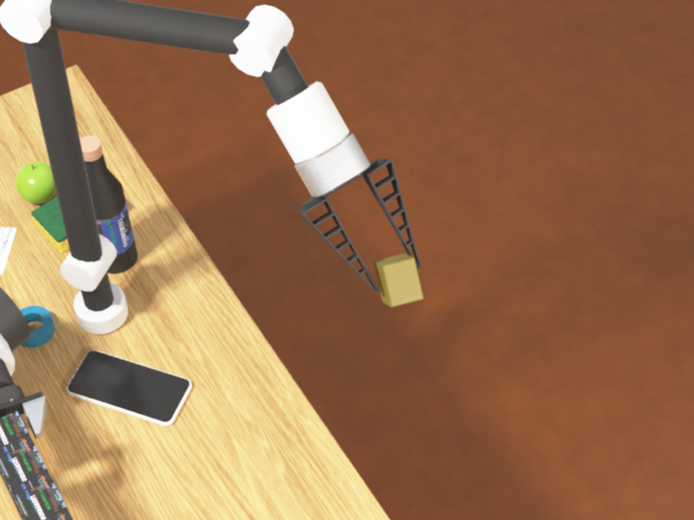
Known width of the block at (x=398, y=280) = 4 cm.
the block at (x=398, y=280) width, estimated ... 4 cm.
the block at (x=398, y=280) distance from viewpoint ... 138 cm.
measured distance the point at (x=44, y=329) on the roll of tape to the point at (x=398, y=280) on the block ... 48 cm.
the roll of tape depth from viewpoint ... 167 cm.
